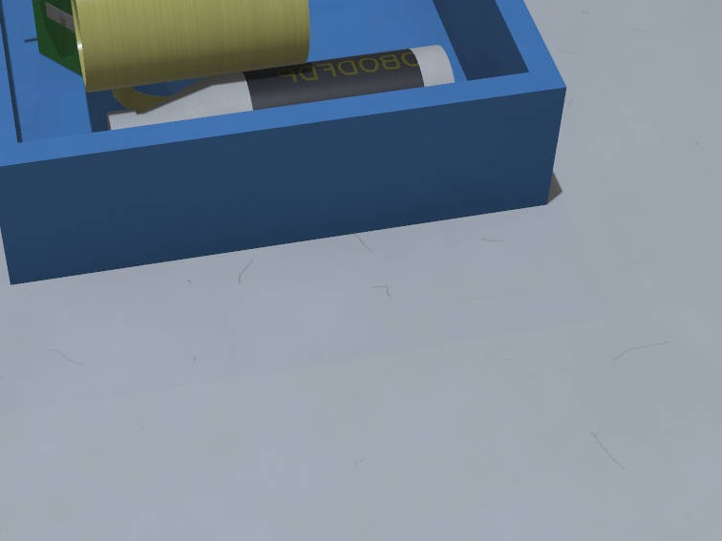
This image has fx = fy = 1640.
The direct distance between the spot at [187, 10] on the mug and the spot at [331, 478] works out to 9 in.
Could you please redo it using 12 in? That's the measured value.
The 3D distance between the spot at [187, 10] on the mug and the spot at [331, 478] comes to 12 in.
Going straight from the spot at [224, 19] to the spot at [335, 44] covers 7 in.
